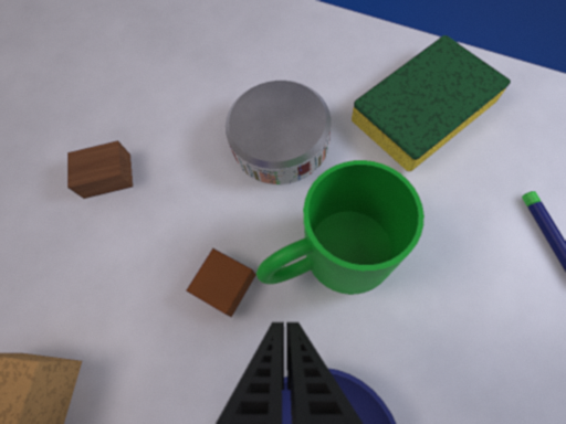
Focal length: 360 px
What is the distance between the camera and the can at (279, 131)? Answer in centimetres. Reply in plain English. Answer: Its depth is about 28 centimeters.
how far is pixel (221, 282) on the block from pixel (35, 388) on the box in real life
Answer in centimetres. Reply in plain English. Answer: Straight line: 12.6 centimeters.
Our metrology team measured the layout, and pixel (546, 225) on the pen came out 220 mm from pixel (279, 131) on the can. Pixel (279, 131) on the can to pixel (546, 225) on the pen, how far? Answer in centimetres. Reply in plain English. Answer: 22 centimeters
